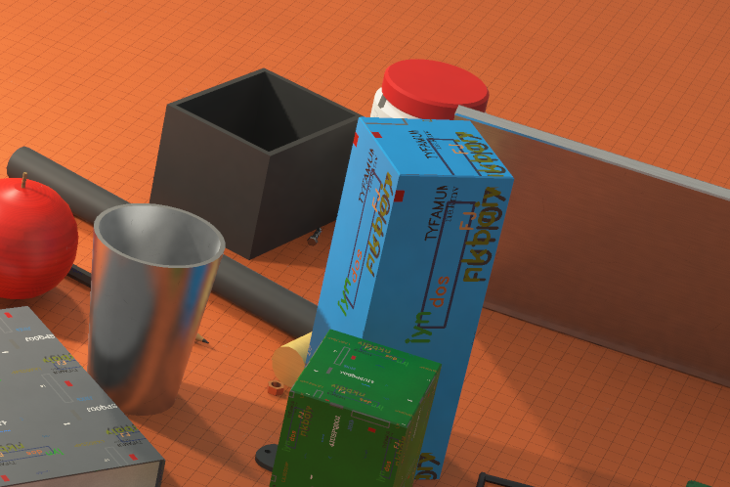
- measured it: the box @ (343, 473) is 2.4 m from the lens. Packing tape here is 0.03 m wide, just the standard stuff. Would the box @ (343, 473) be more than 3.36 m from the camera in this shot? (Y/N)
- N.
